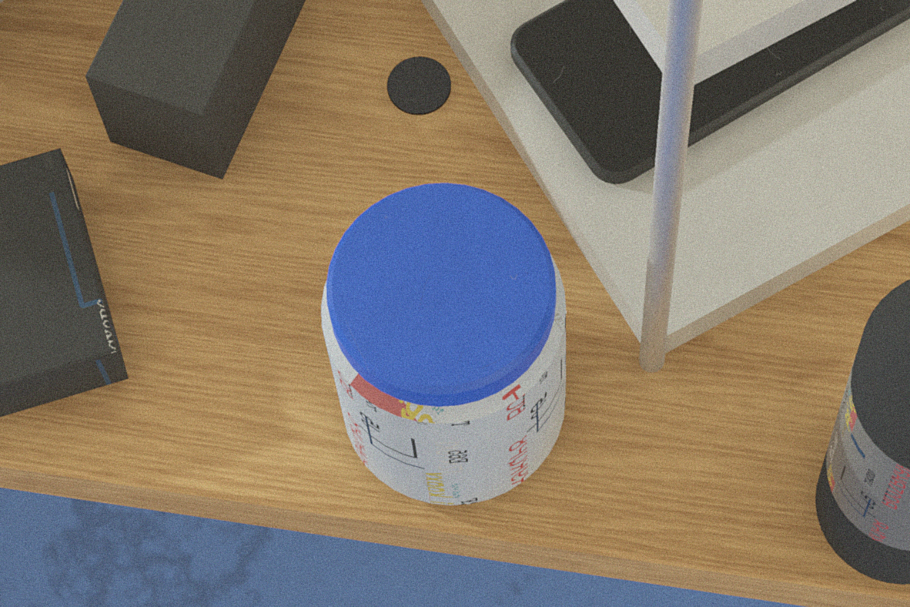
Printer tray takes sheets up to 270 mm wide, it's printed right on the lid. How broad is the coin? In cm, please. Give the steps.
Distance from the camera: about 92.3 cm
Edges: (387, 85), (450, 85)
Apparent span = 450 - 387 = 63 px
Focal length: about 2420 px
Physical span = distance from the camera * apparent span / focal length = 92.3 * 63 / 2420 = 2.4 cm
